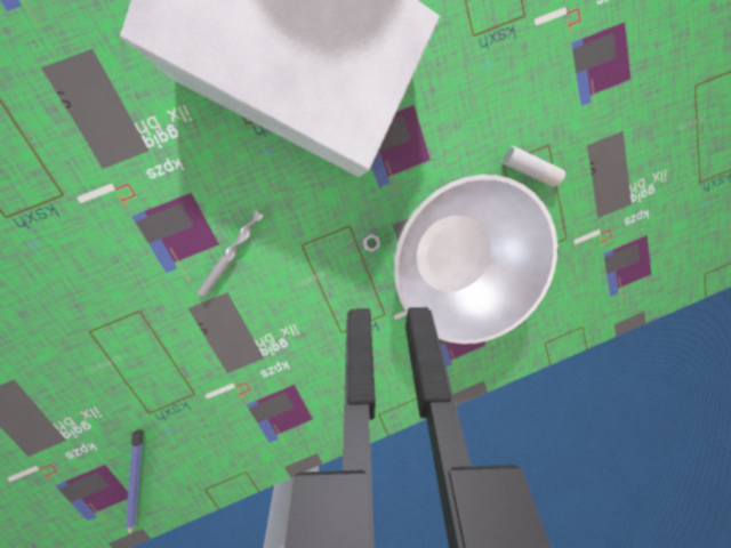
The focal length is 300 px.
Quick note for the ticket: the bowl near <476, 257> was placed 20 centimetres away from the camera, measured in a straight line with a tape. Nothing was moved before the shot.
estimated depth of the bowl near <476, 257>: 20 centimetres
